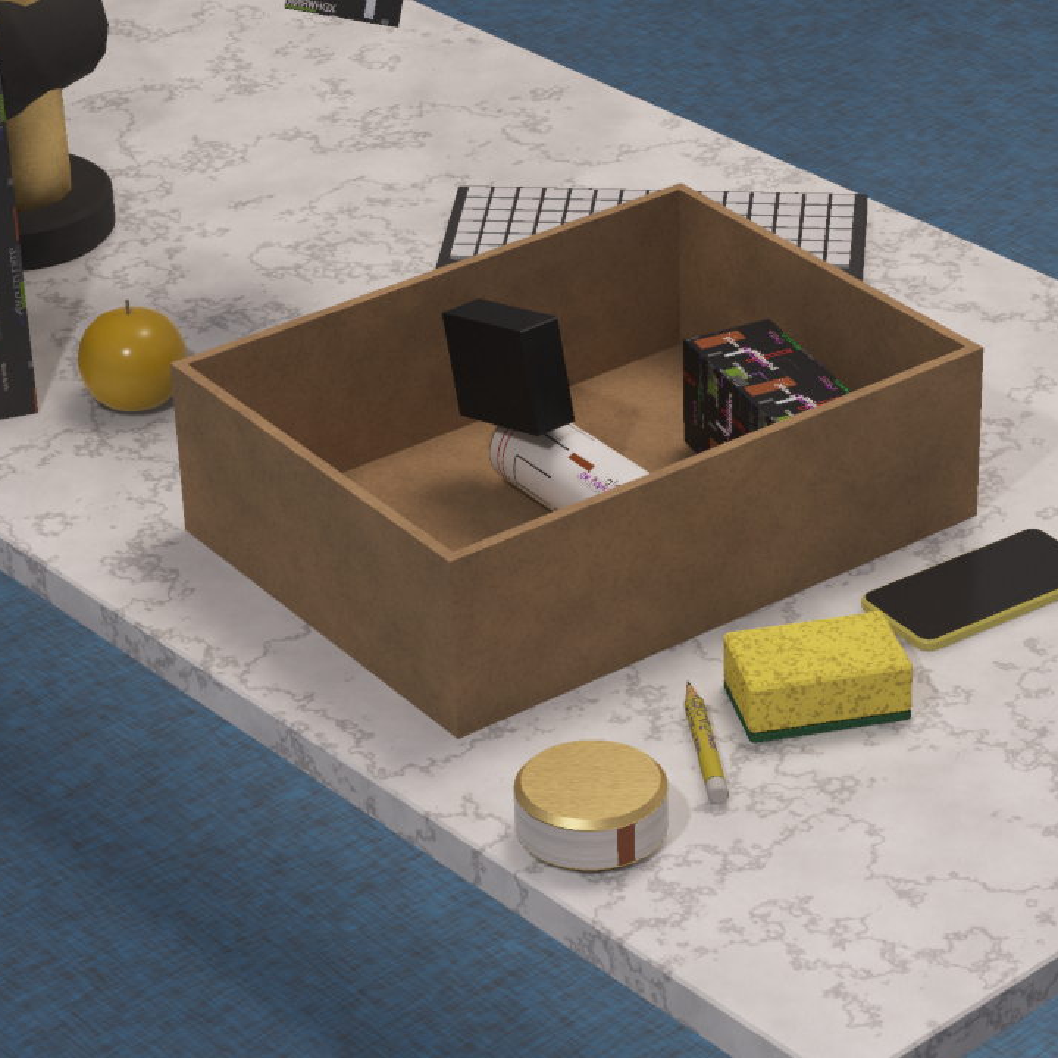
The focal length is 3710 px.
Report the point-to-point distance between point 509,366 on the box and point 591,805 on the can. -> 0.38 m
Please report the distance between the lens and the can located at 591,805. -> 2.02 m
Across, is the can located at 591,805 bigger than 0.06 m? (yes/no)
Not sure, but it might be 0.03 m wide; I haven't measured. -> yes
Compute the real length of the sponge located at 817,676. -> 0.11 m
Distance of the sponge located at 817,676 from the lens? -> 2.11 m
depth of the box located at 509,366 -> 2.3 m
